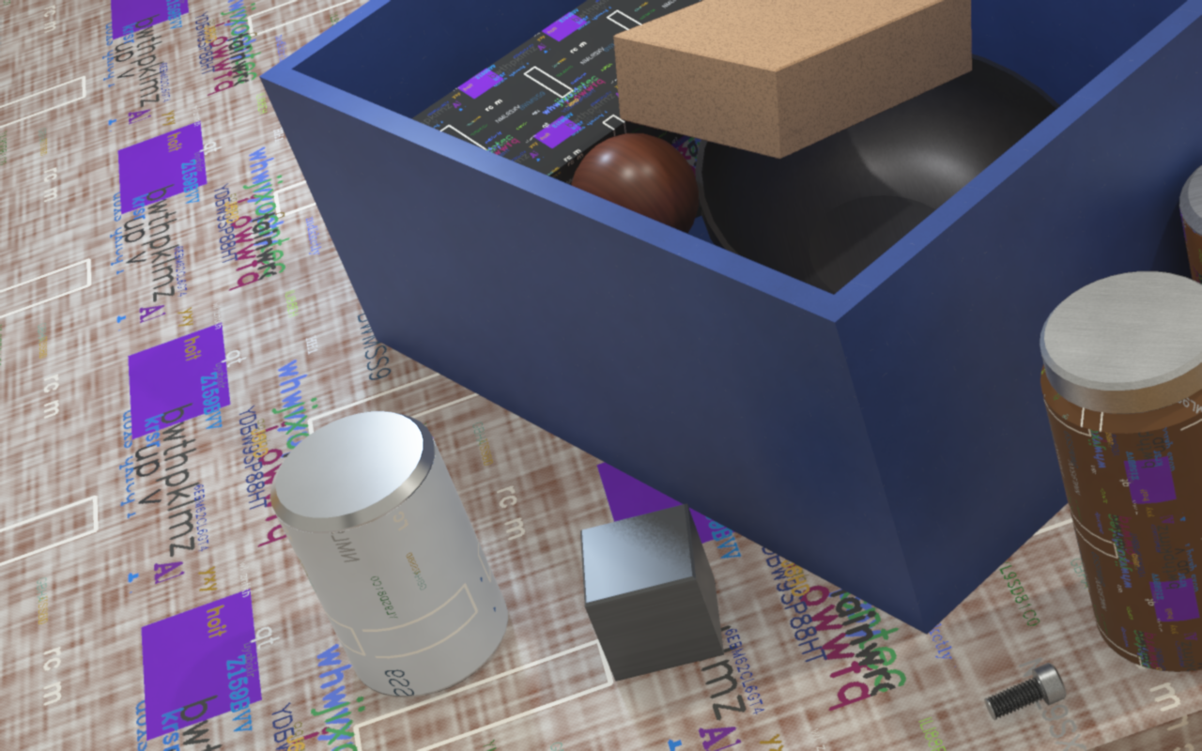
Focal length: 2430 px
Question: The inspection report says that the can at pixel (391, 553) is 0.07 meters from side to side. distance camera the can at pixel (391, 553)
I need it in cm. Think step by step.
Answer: Real size = 7.0 cm (given)
Endpoints: (315, 592), (467, 516)
Apparent size = √((467 − 315)² + (592 − 516)²) = 170 px
Distance from the camera = focal length × real size / apparent size = 2430 × 7.0 / 170 = 100.1 cm
